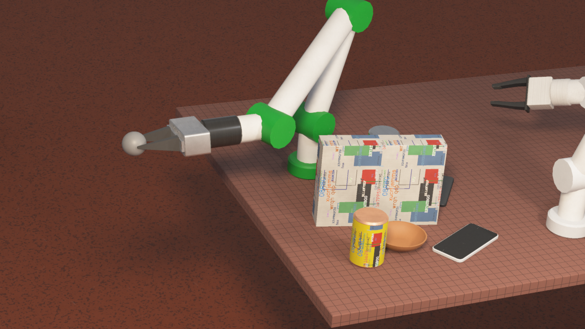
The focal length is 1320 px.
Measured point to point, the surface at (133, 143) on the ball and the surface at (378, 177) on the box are 2ft apart.
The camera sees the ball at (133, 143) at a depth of 9ft.
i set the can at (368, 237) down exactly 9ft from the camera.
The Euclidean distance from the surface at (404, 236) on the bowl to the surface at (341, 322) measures 1ft.
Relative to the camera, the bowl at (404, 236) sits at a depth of 10ft.
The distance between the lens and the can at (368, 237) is 9ft.
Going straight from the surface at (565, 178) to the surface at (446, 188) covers 1ft.
